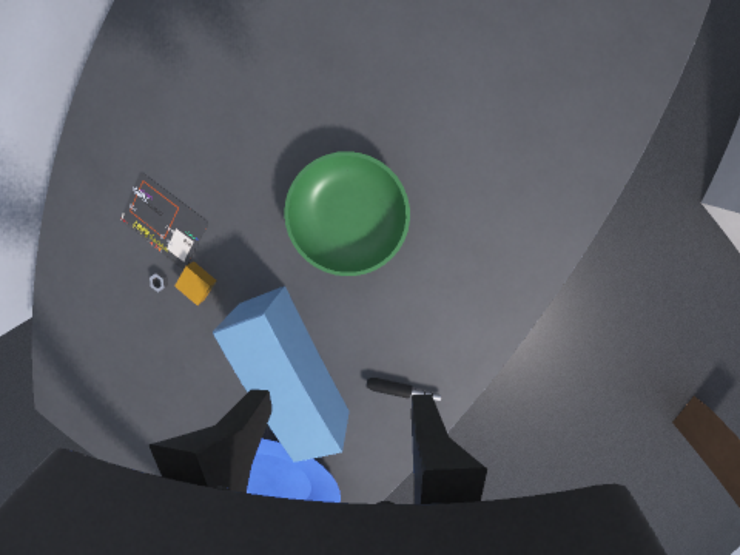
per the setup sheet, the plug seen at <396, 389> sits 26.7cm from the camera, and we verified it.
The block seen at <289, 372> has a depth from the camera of 22.3cm.
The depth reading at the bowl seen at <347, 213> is 23.6cm.
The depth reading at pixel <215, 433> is 7.1cm.
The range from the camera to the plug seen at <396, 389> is 26.7cm.
